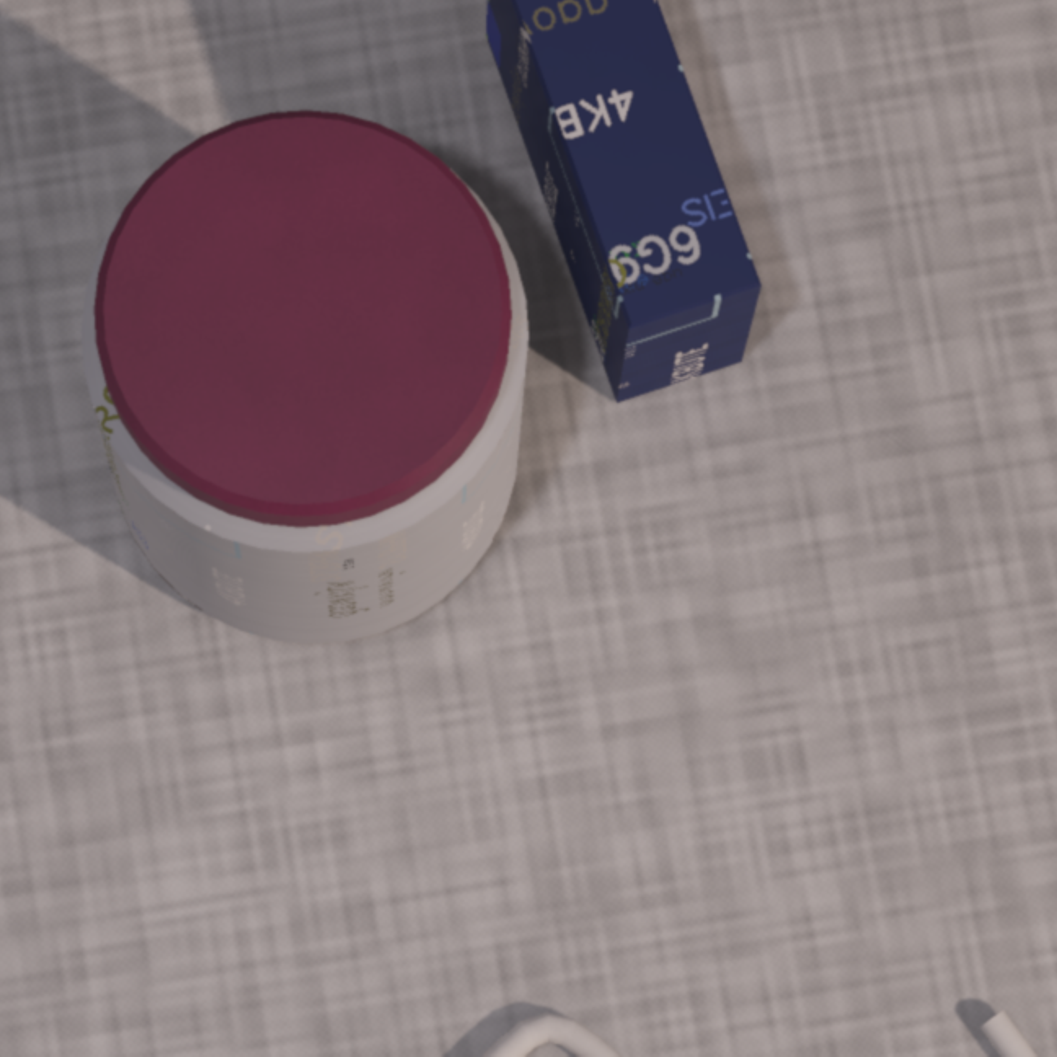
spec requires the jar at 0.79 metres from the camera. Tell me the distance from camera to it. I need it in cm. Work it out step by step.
Real span: about 8.7 cm
Edges: (100, 428), (526, 322)
Span in the image = sqrt((526 - 100)^2 + (428 - 322)^2) = 439 px
Focal length: about 5380 px
Depth = focal length * real span / span in the image = 5380 * 8.7 / 439 = 106.6 cm
